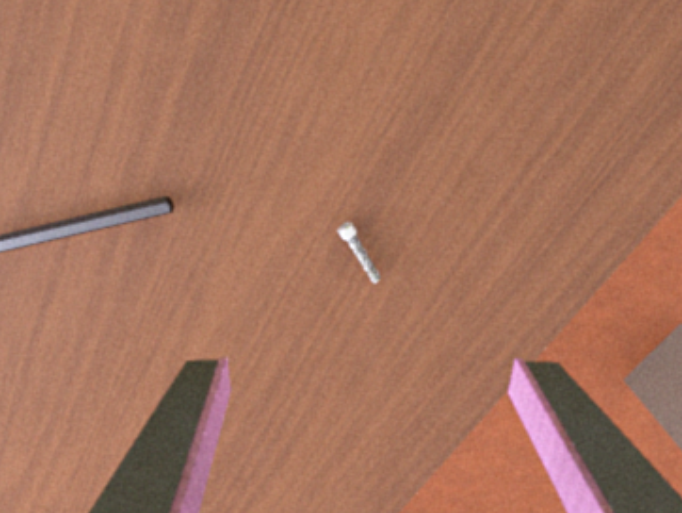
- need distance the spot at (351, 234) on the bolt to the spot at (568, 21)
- 102 mm
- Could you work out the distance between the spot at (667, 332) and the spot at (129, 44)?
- 1691 mm
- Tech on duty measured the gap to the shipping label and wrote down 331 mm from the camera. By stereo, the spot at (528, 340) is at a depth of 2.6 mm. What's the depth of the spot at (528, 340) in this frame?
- It looks closer to 216 mm, so I'd double-check that 2.6 mm.
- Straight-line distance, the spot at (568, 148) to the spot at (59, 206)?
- 193 mm
